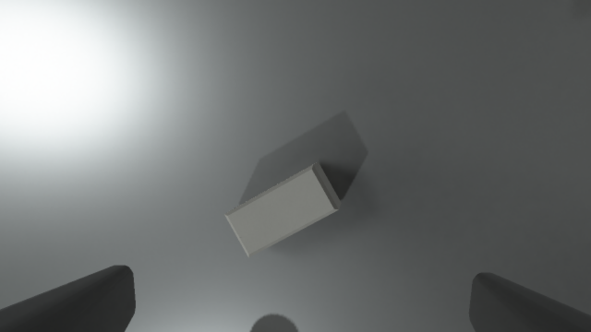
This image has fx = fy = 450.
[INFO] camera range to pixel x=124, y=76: 23.6 cm
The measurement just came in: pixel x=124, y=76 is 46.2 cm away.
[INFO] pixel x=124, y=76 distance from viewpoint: 46.2 cm
